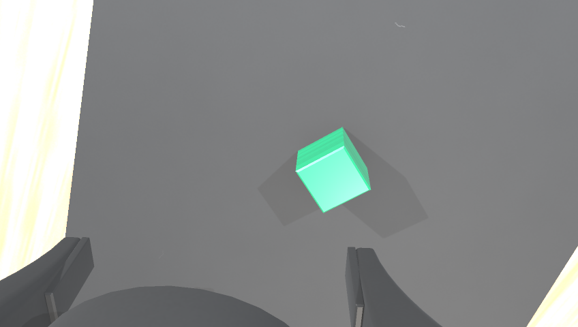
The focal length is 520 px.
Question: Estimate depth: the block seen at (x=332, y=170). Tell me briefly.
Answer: It's about 202 millimeters away.

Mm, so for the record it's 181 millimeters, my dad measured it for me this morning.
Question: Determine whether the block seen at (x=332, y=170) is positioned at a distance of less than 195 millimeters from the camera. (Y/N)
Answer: Y

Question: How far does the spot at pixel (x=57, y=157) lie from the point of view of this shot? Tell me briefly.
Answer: The depth is 208 millimeters.

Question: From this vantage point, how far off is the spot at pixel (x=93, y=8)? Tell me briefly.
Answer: That's 182 millimeters.

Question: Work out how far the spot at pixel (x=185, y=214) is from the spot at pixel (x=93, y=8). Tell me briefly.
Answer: I get 87 millimeters.

